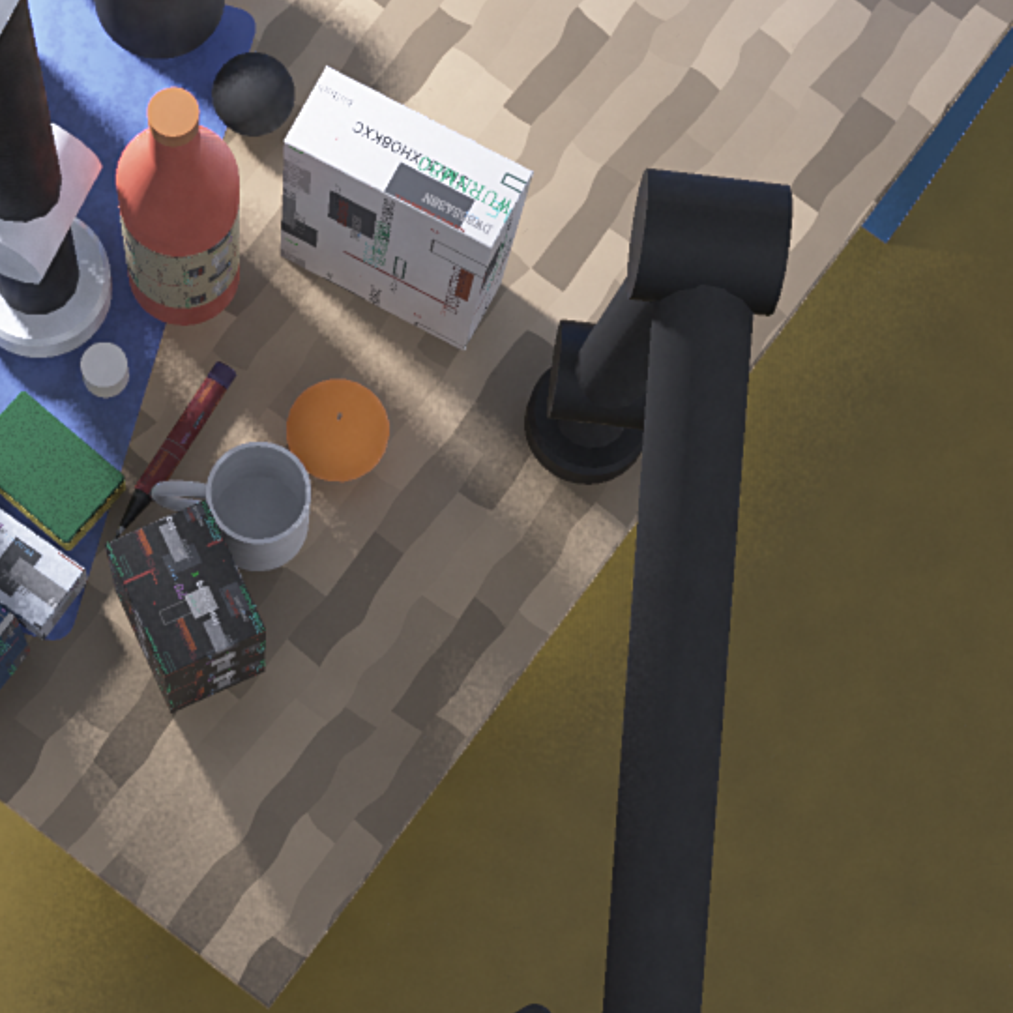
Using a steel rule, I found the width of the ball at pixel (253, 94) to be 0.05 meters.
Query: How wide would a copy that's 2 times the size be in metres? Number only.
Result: 0.1
